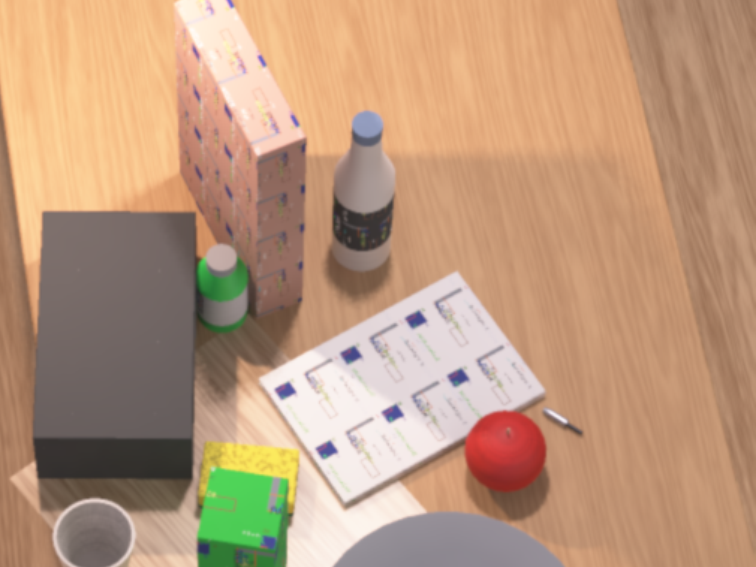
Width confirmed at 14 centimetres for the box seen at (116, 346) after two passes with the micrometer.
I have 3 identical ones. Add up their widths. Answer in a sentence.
That comes to 42 centimetres.
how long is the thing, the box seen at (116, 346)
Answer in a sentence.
Along its longest axis, the box seen at (116, 346) measures 24 centimetres.
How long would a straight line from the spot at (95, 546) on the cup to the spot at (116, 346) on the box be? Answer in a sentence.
Going straight from the spot at (95, 546) on the cup to the spot at (116, 346) on the box covers 18 centimetres.
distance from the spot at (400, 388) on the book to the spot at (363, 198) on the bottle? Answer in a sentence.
The vector from the spot at (400, 388) on the book to the spot at (363, 198) on the bottle has a length of 18 centimetres.
